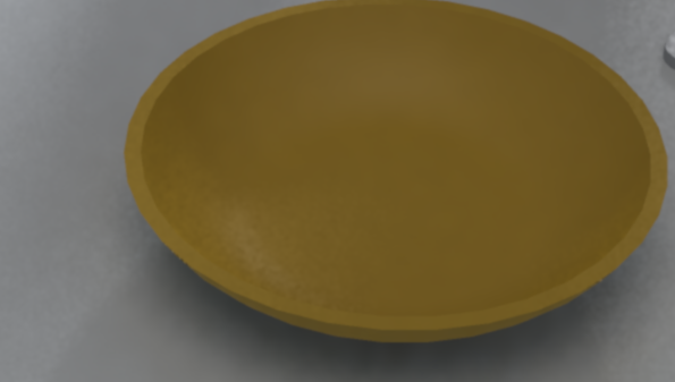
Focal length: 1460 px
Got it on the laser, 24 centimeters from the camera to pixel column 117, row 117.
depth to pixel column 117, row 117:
24 centimeters.
